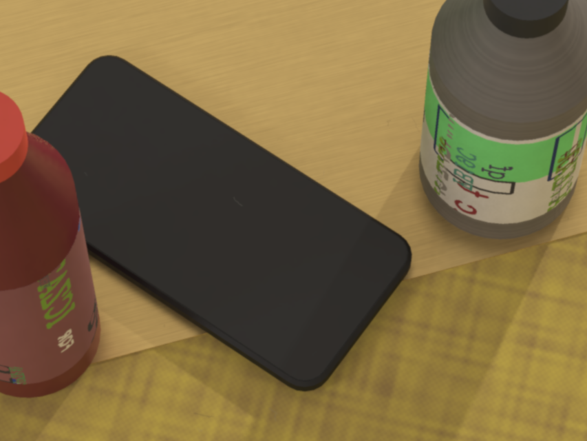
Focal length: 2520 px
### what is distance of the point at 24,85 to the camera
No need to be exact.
103cm

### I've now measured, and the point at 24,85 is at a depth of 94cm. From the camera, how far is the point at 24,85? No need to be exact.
94cm

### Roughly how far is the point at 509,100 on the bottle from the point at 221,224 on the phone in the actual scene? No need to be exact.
13cm

